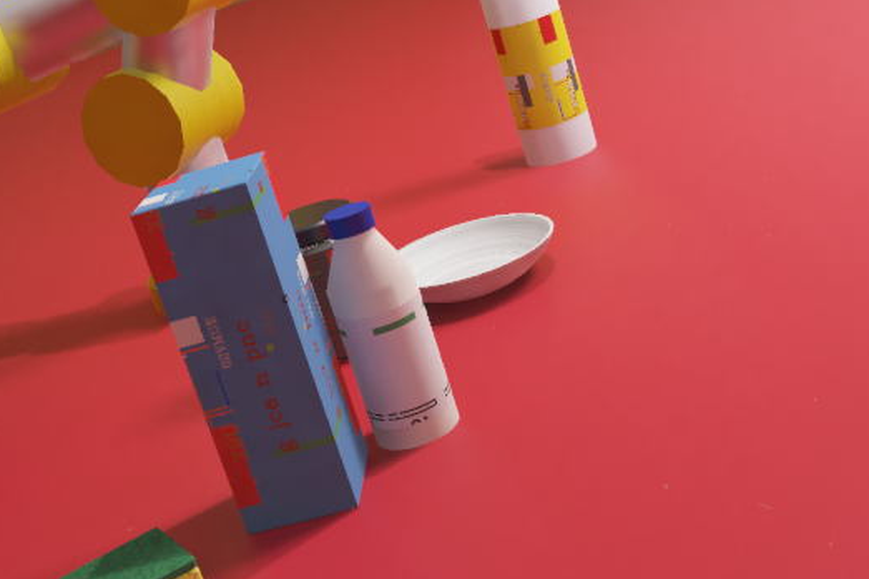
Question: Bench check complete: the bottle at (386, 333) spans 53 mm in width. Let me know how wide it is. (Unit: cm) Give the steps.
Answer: Actual span = 5.3 cm (as stated)
No estimate is needed, so the answer is 5.3 cm.
